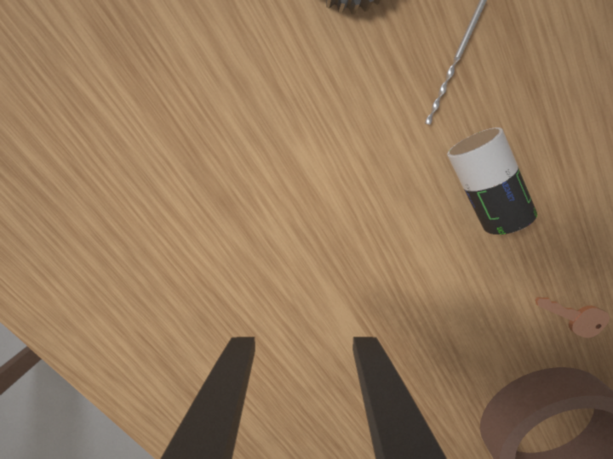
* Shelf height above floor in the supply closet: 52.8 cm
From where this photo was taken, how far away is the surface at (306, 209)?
The depth is 17.3 cm.
